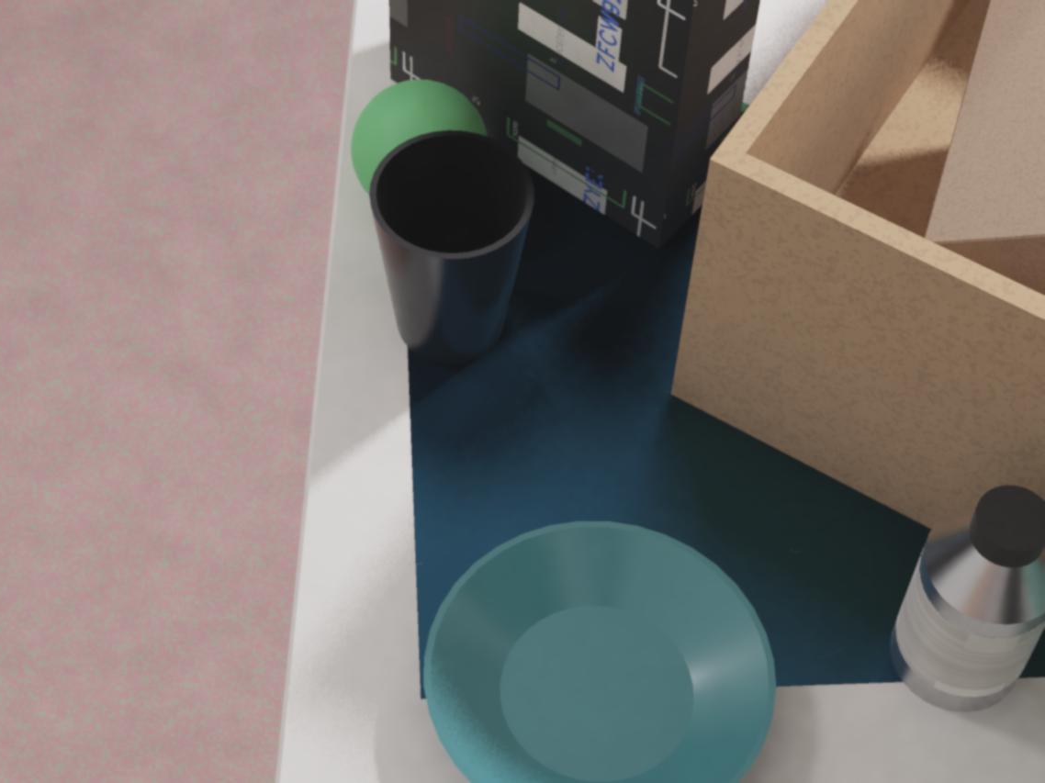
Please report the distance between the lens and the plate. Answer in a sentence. I'd say 941 millimetres.
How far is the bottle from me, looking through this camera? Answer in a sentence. It's 868 millimetres away.
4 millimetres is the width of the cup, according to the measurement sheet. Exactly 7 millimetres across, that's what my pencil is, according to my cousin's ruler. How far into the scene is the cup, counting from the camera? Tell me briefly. Estimated at 1023 millimetres.
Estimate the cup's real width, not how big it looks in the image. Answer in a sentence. About 66 millimetres, going by the photo. Is 4 millimetres a typo?
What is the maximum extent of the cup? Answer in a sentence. It's about 109 millimetres long.
